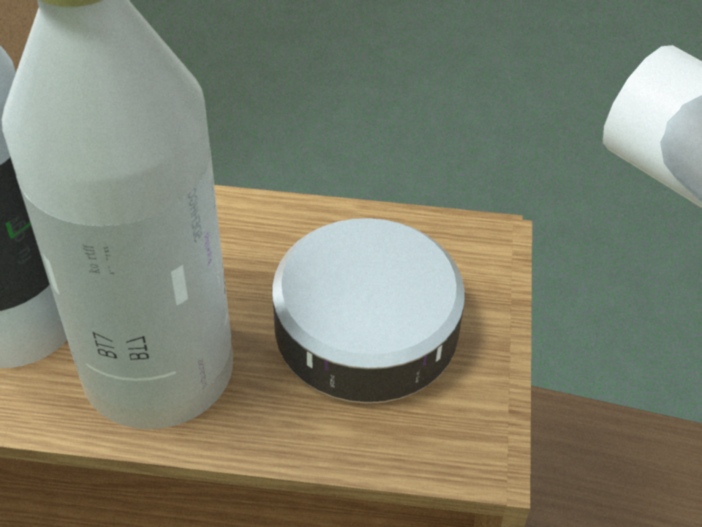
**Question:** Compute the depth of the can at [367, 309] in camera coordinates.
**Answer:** 18 in

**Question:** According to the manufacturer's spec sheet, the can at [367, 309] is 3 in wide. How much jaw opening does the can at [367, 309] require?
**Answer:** 3 in

